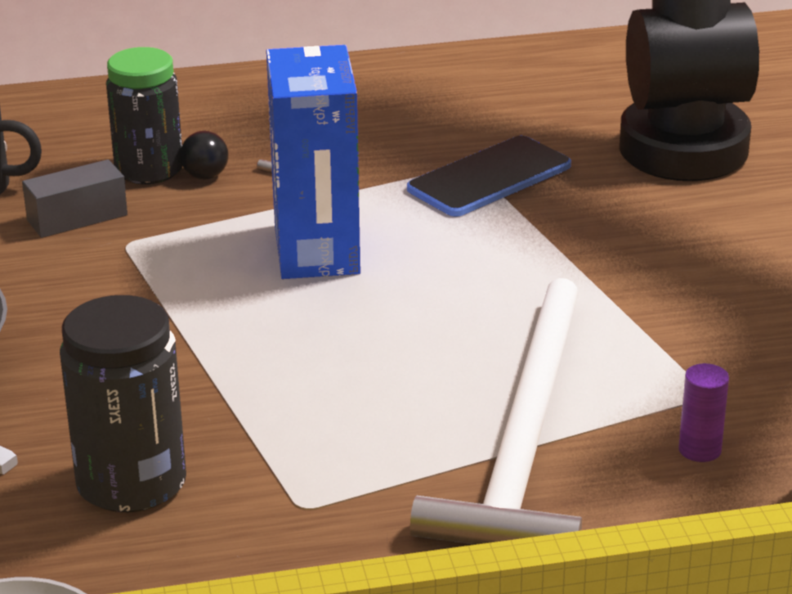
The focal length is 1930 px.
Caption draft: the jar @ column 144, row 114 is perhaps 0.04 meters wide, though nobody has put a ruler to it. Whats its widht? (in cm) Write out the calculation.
Distance ≈ 167.7 cm
Endpoints: (109, 118), (179, 112)
Apparent span = sqrt((179 - 109)^2 + (118 - 112)^2) = 70 px
Real span = distance * apparent span / focal length = 167.7 * 70 / 1930 = 6.1 cm
